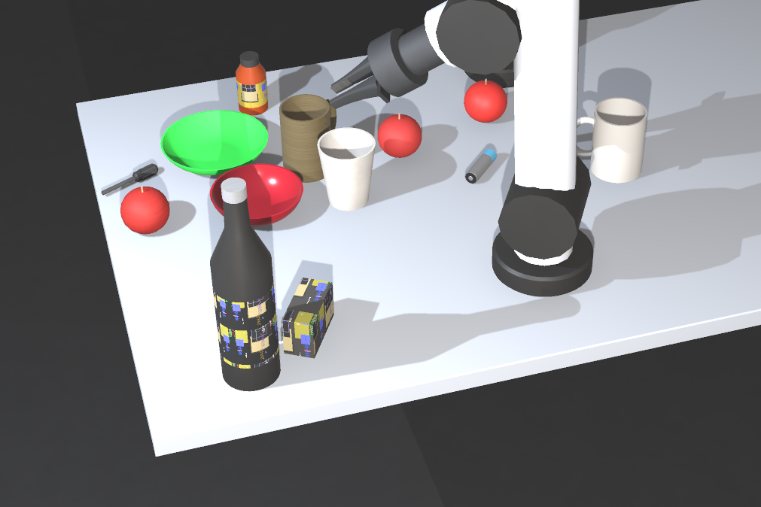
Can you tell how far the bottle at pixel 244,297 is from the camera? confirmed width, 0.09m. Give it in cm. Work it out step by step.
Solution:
Physical size ≈ 9.0 cm, as given
Edge pixels: (212, 287), (272, 281)
Size in the image = √((272 - 212)² + (287 - 281)²) = 60 px
Focal length ≈ 1520 px
Distance from the camera = focal length · physical size / size in the image = 1520 · 9.0 / 60 = 228.0 cm
